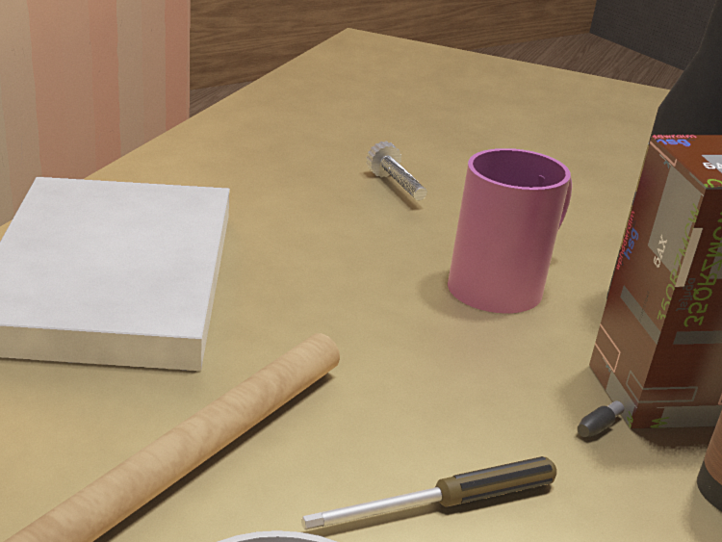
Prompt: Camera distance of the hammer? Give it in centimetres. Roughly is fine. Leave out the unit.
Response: 50

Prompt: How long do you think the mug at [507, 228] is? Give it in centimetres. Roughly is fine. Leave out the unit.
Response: 11

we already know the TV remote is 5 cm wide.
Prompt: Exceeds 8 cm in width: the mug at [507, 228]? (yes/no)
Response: No.

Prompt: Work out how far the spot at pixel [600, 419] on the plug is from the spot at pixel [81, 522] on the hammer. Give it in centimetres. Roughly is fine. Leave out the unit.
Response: 31

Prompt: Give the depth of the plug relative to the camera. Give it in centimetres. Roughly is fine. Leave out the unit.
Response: 60

